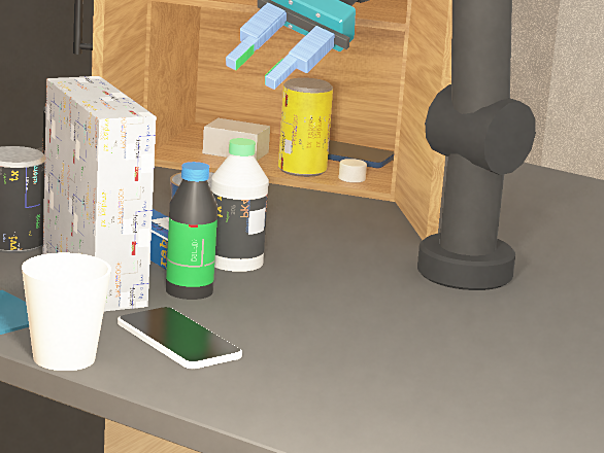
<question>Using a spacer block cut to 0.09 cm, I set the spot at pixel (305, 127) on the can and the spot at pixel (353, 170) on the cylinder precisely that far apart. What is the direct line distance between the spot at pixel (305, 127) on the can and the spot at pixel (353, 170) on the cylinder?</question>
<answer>About 0.09 metres, going by the photo. Is 0.09 cm a typo?</answer>
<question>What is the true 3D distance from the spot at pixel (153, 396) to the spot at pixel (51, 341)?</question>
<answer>0.12 metres</answer>
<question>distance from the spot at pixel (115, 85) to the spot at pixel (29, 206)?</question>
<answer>0.29 metres</answer>
